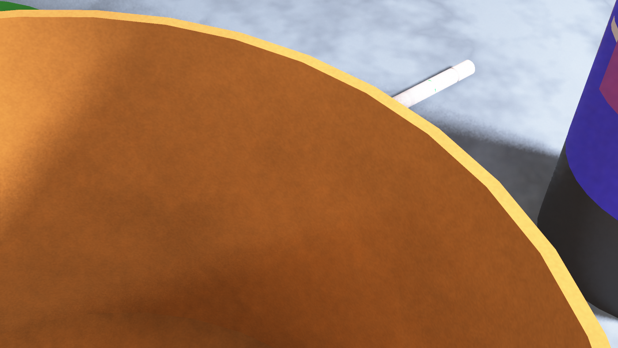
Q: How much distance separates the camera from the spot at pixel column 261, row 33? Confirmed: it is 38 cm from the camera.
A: Based on your figure, 38 cm.
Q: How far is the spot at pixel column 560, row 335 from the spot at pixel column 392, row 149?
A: It comes to 5.4 cm.
